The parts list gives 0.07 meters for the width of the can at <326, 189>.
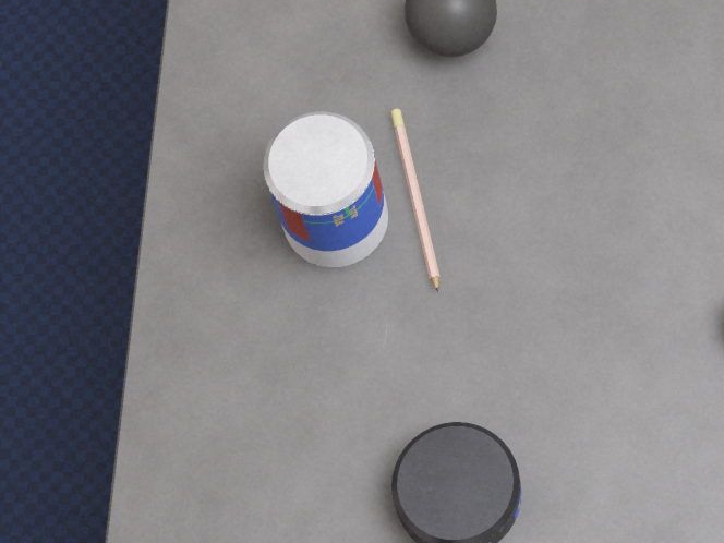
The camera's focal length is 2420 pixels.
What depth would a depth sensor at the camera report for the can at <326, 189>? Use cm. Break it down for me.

Real span = 7.0 cm (your figure)
Edge pixels: (275, 206), (378, 172)
Apparent span = √((378 - 275)² + (206 - 172)²) = 108 px
Depth = focal length · real span / apparent span = 2420 · 7.0 / 108 = 156.9 cm
